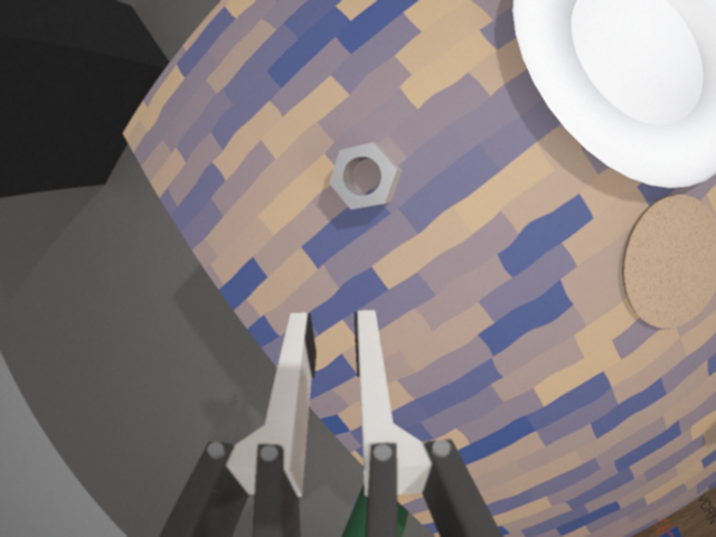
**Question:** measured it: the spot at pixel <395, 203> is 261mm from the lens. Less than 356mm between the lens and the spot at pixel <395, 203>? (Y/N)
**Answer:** Y

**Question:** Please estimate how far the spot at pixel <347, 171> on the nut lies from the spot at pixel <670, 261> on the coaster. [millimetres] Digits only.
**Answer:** 267

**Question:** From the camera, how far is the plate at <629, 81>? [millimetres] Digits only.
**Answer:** 181

